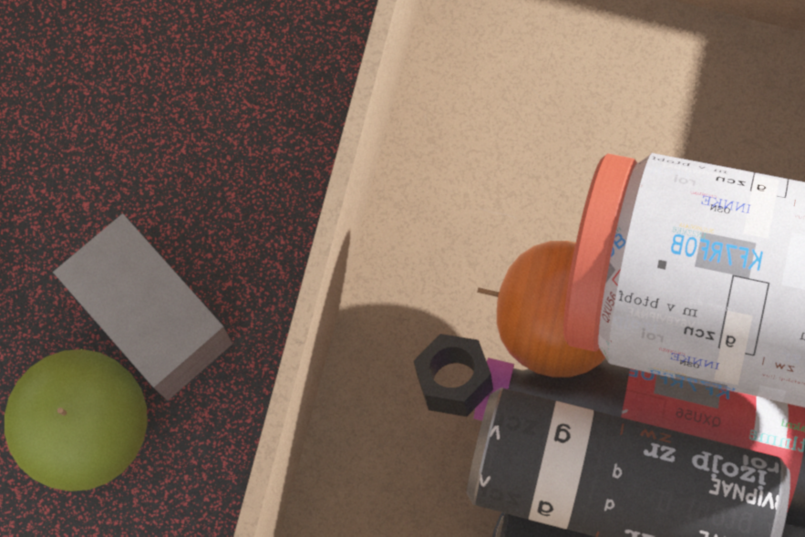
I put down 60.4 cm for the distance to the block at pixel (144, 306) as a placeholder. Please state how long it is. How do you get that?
Distance from the camera ≈ 74.4 cm
Edges: (88, 242), (201, 371)
Apparent size = √((201 - 88)² + (371 - 242)²) = 171 px
Focal length ≈ 1530 px
Physical size = distance from the camera · apparent size / focal length = 74.4 · 171 / 1530 = 8.3 cm
